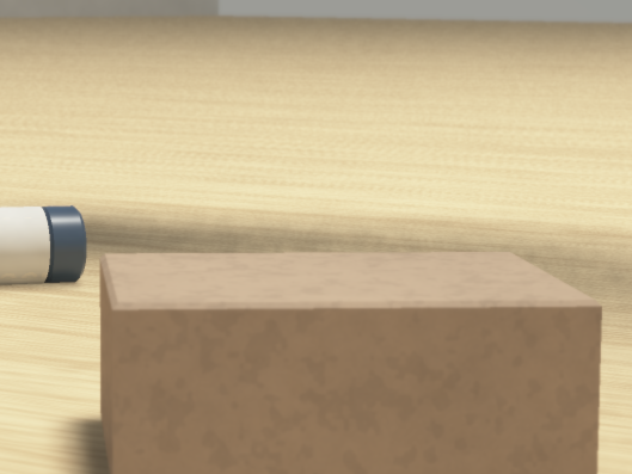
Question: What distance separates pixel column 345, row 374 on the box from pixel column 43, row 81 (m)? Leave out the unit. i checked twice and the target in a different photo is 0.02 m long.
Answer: 1.4

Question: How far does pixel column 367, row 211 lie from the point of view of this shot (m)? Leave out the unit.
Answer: 0.73

